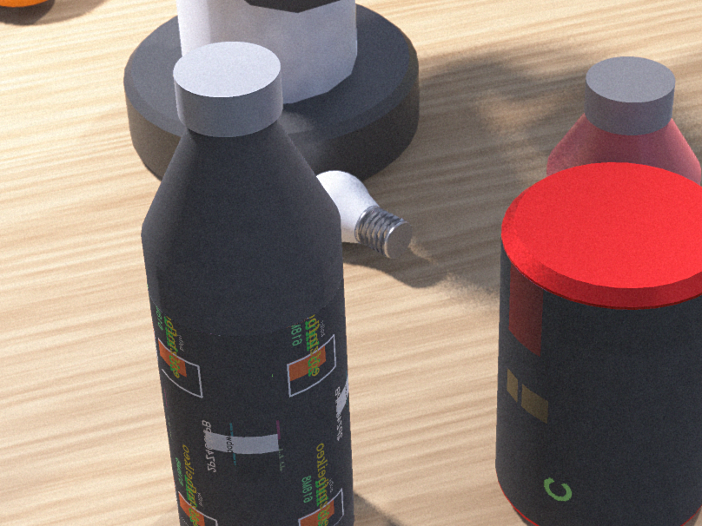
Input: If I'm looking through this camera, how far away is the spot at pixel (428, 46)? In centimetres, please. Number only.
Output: 83.3
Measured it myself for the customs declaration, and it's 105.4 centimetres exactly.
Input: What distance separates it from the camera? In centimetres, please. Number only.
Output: 105.4
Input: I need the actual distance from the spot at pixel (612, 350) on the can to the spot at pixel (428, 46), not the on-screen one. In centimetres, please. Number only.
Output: 44.2
